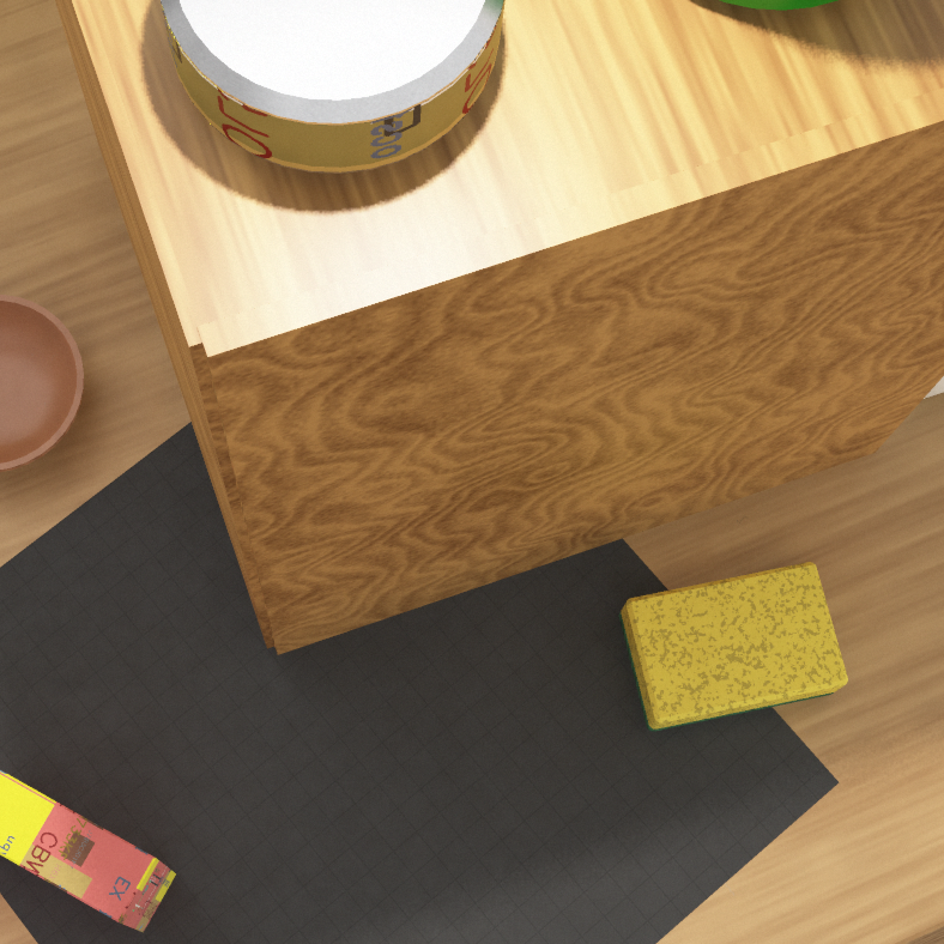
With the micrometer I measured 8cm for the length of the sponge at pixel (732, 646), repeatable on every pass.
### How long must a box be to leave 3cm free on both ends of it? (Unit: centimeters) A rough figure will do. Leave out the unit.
14

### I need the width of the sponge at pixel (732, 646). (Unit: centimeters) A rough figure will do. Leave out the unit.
5

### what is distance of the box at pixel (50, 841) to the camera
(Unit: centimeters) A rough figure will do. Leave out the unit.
65

